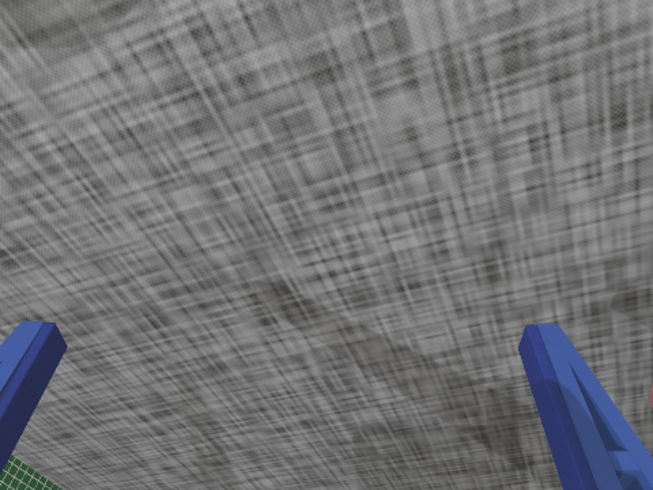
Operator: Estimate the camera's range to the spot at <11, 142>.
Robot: Around 12.3 cm
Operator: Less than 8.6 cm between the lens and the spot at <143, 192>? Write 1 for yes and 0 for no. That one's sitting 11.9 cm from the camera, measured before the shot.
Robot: 0
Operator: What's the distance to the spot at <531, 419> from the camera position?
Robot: Around 16.5 cm
